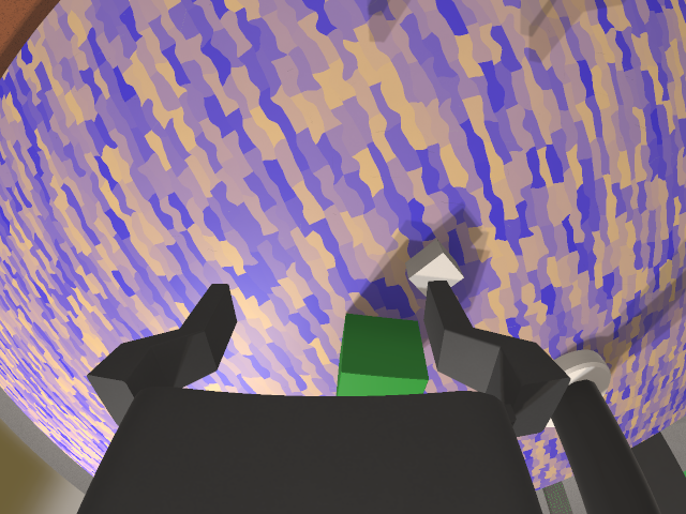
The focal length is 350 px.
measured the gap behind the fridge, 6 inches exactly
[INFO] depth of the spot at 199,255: 9 inches
